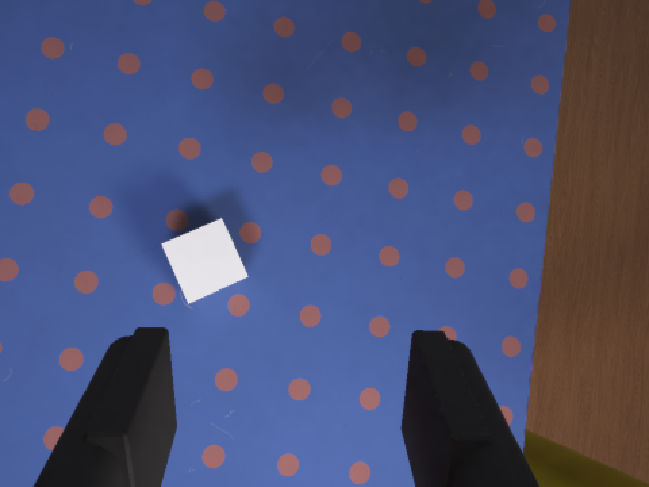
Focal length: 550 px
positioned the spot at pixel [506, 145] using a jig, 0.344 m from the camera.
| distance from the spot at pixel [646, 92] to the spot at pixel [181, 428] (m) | 1.433 |
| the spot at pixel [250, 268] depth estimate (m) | 0.305 |
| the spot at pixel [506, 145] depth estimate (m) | 0.344 |
